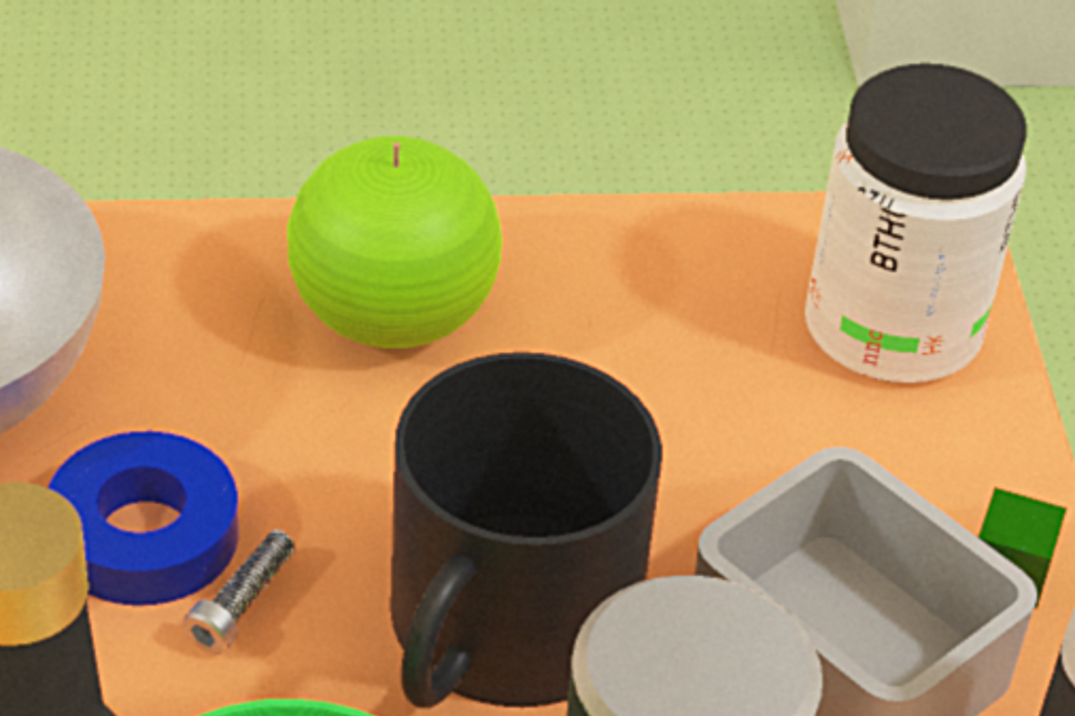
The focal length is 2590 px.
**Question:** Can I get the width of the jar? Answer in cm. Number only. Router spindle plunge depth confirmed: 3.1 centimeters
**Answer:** 6.9

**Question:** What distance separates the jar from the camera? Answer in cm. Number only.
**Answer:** 93.9

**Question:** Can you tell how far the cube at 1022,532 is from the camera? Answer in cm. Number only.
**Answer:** 91.7

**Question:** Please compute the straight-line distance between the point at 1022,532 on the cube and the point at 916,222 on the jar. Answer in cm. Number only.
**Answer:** 11.9

